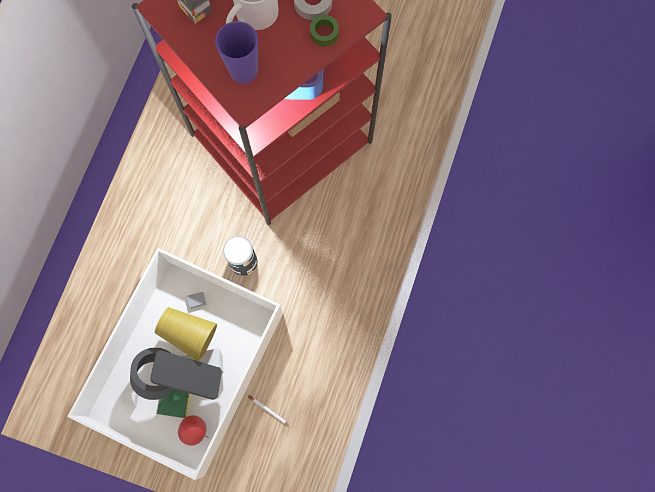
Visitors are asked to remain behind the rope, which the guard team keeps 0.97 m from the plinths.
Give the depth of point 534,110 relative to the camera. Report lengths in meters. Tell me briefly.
2.52 m.
